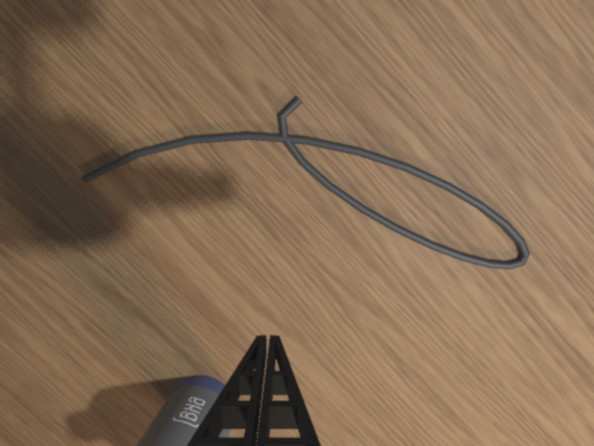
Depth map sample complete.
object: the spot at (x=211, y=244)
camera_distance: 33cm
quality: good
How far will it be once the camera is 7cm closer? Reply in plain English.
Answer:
Going by the figure you gave, it's 26cm.
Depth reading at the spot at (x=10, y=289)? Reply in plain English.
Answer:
37.4cm.
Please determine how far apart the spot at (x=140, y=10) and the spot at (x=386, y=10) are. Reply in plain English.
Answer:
17.6cm
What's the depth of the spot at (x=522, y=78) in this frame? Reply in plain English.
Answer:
26.3cm.
